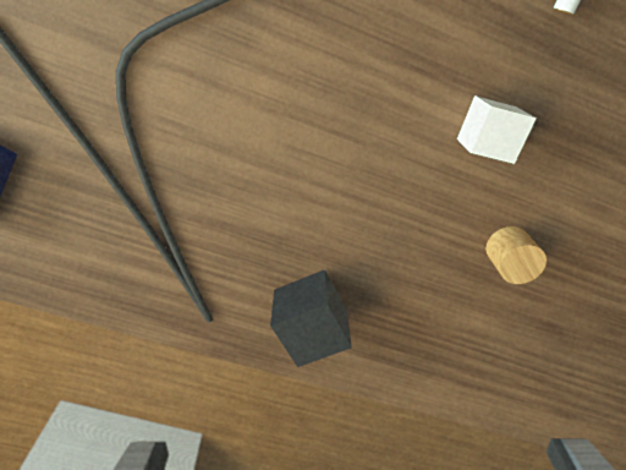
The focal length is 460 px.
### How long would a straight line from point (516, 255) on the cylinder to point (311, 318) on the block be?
It's about 5.4 inches.

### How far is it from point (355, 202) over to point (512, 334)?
The distance is about 6.8 inches.

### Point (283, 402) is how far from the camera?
It's roughly 60.9 inches from the lens.

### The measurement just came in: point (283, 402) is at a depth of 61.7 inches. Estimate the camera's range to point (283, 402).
No need to estimate: it's 61.7 inches.

